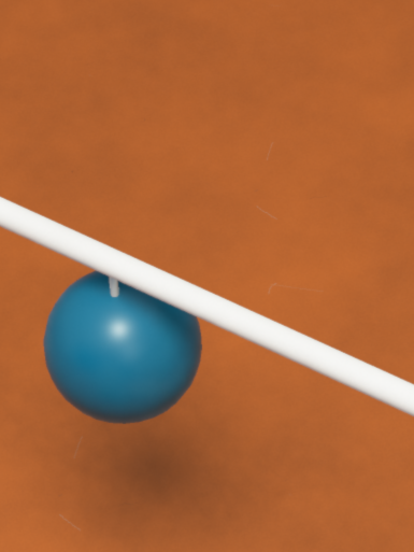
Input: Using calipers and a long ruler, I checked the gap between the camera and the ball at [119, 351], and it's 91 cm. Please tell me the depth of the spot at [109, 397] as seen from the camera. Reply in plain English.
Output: The depth is 92 cm.
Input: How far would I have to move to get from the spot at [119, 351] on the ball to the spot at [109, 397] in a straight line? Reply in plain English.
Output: It comes to 2 cm.
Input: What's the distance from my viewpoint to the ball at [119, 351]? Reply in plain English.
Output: That's given as 91 cm.
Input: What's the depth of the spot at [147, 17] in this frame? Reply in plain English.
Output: The depth is 125 cm.
